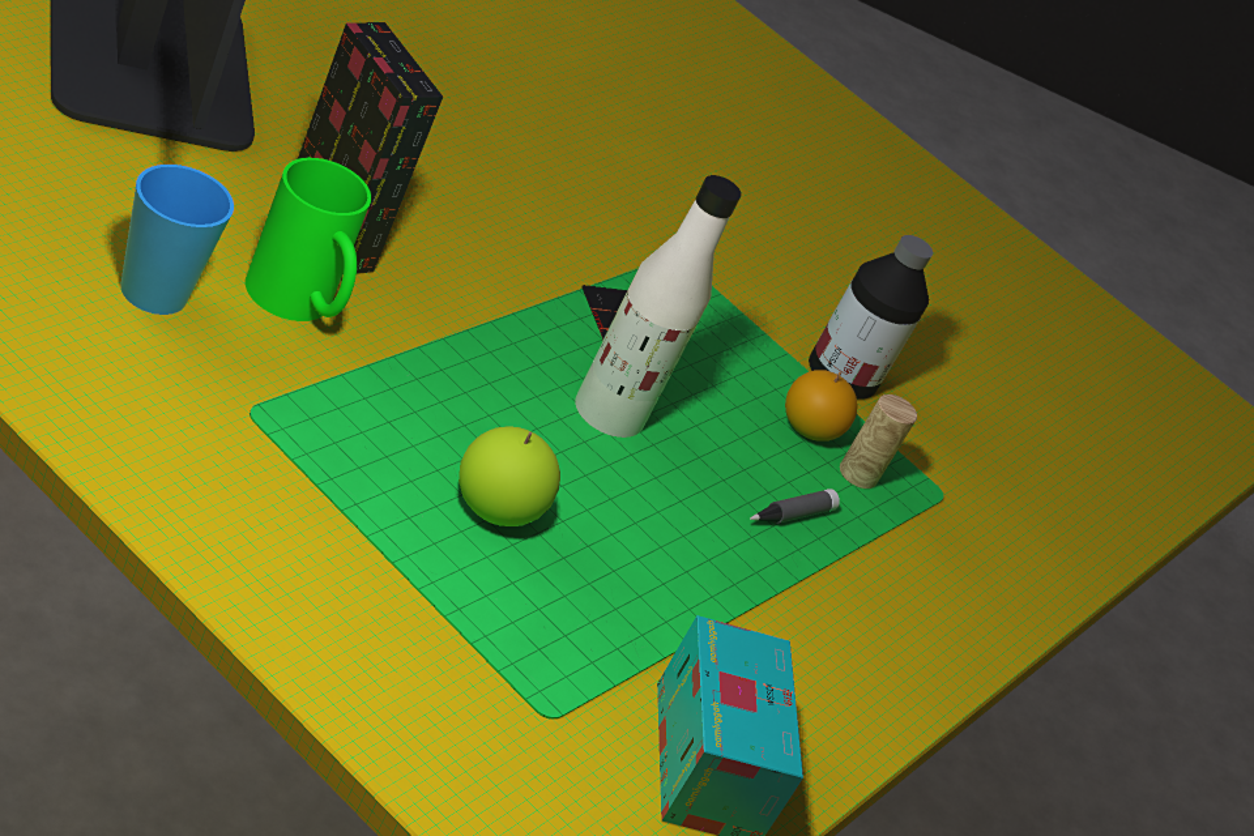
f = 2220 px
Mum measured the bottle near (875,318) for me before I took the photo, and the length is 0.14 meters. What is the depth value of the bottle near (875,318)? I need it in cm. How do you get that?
True size ~ 14.0 cm (your figure)
Edges: (841, 376), (921, 239)
Size in pixels = sqrt((921 - 841)**2 + (376 - 239)**2) = 159 px
Depth = focal length * true size / size in pixels = 2220 * 14.0 / 159 = 195.5 cm
